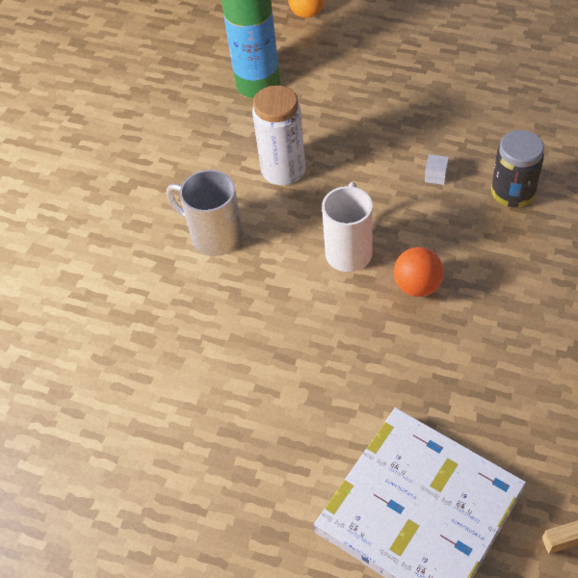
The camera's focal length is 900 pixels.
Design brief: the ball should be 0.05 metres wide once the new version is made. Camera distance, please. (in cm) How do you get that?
Real span: about 6.7 cm
Edges: (394, 272), (443, 272)
Span in the image = 443 - 394 = 49 px
Depth = focal length * real span / span in the image = 900 * 6.7 / 49 = 123.1 cm
